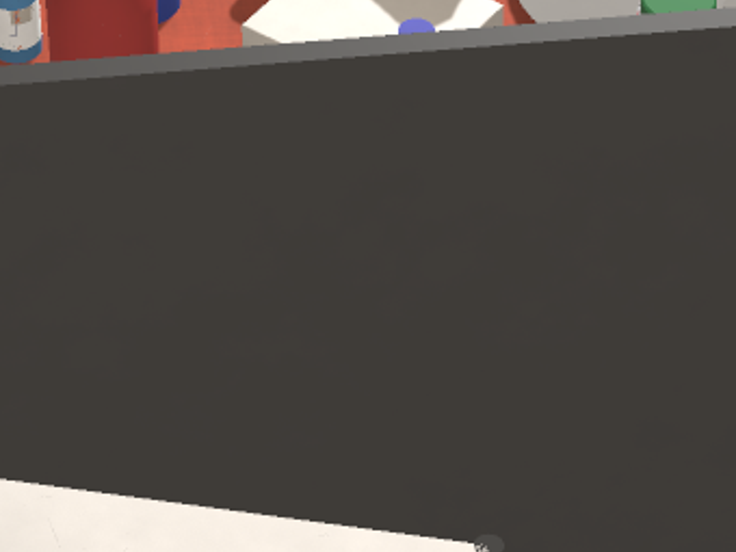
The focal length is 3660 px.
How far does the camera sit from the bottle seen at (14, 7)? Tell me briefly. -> 3.14 m from the camera.
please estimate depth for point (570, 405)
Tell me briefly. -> 2.8 m, roughly.
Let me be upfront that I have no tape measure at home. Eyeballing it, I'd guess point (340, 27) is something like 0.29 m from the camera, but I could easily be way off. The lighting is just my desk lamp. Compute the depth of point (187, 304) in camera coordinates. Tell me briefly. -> Approximately 2.67 m.
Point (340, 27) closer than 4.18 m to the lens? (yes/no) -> yes
